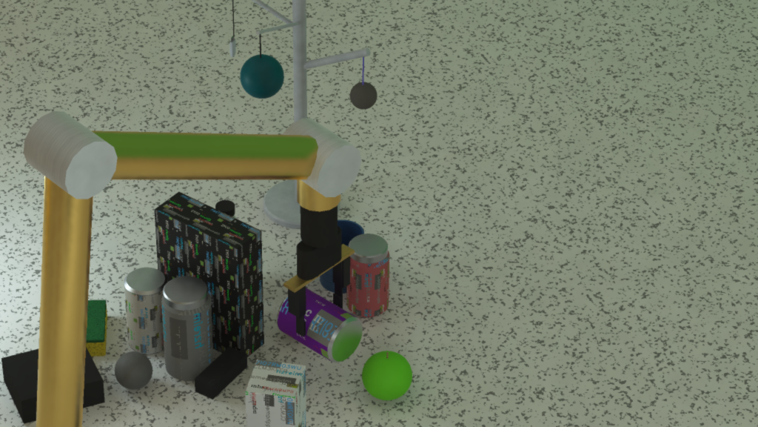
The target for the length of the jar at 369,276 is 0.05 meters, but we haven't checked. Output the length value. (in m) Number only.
0.13

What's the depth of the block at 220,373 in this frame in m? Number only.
3.54

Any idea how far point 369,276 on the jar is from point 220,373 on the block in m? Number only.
0.28

